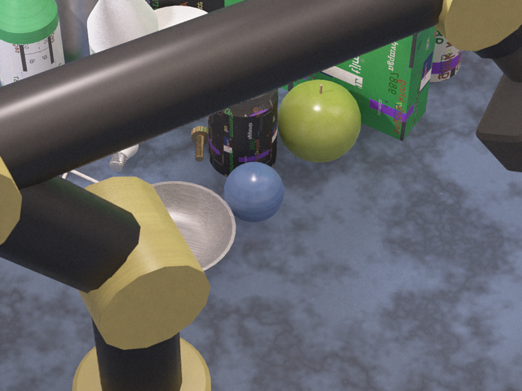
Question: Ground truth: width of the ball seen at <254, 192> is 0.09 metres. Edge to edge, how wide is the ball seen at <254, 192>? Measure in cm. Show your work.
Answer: Actual size ≈ 9.0 cm (your figure)
So the width is 9.0 cm.
